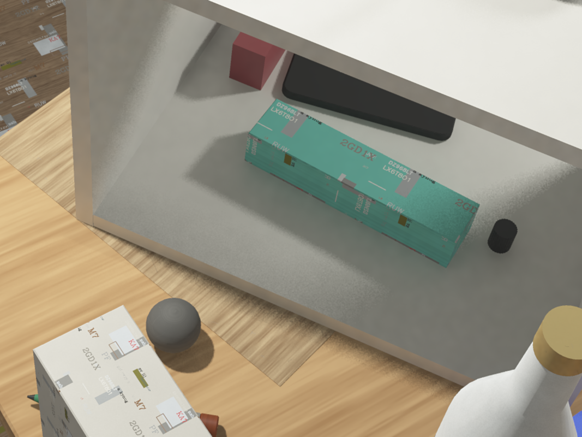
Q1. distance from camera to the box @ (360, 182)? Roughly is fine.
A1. Roughly 95 cm from the viewpoint.

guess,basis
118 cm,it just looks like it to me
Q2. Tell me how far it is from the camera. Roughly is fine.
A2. 95 cm, roughly.

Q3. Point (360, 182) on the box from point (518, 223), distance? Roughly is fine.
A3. Just about 14 cm.

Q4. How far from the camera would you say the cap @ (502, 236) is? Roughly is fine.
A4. Looks like 96 cm.

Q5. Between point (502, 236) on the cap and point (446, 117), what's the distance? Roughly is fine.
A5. 13 cm or so.

